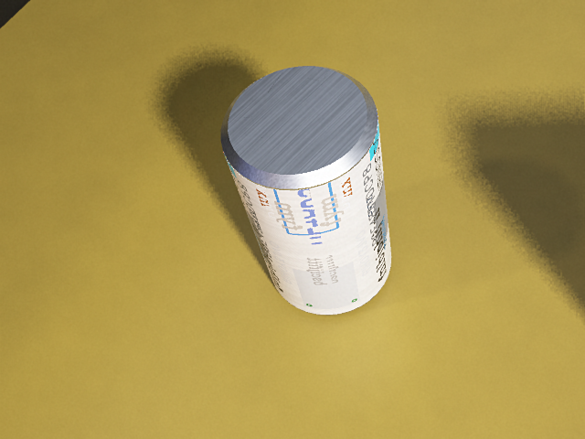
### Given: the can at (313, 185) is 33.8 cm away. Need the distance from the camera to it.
33.8 cm

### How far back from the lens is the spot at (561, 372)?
41.3 cm

